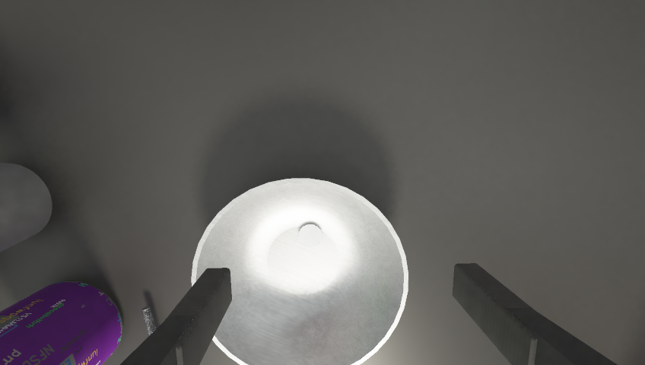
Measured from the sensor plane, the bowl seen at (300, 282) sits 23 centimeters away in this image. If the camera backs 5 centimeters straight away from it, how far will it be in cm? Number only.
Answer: 28
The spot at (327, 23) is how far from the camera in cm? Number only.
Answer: 20.6
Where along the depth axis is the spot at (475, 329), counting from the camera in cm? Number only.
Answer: 24.5
